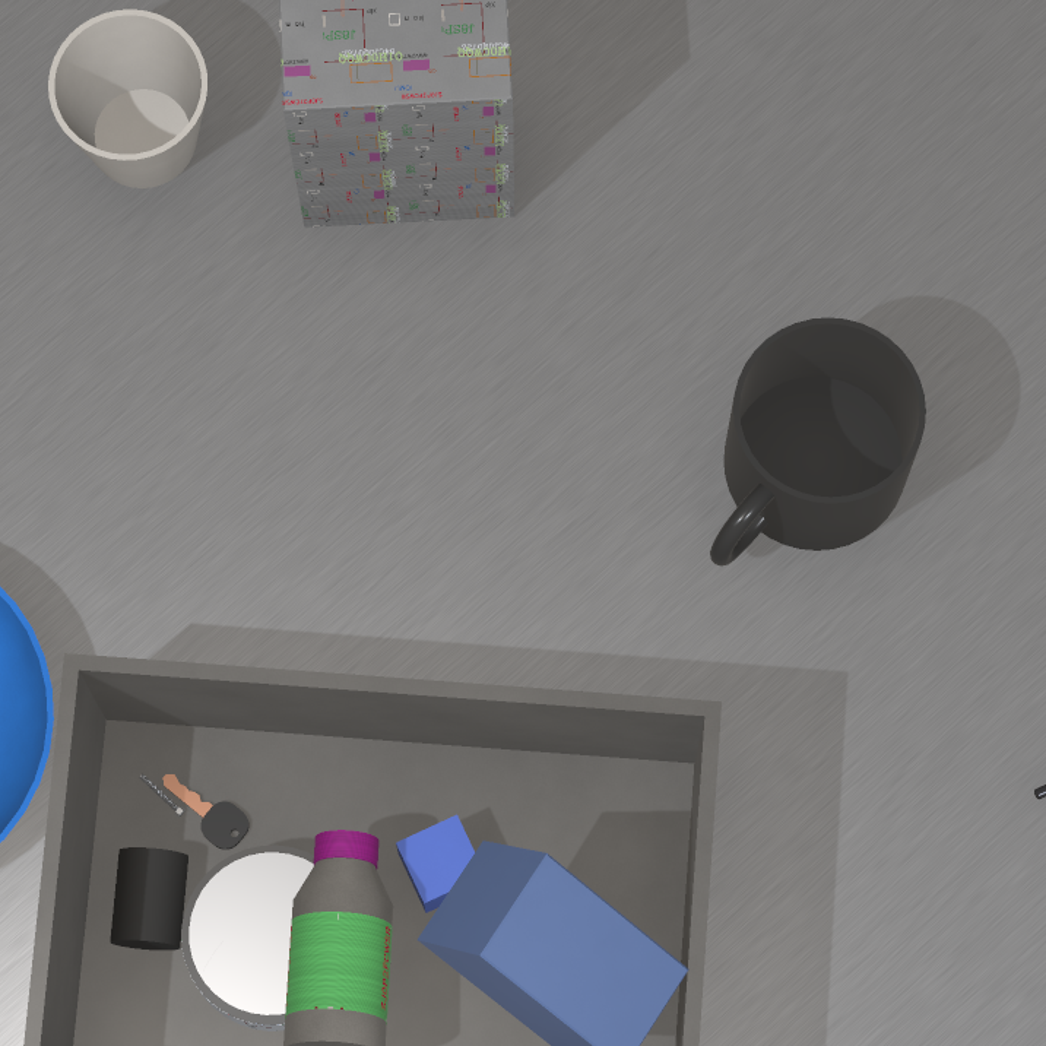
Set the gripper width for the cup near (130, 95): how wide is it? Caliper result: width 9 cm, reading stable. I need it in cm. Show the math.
Actual span ≈ 9.0 cm (as stated)
Answer: 9.0 cm
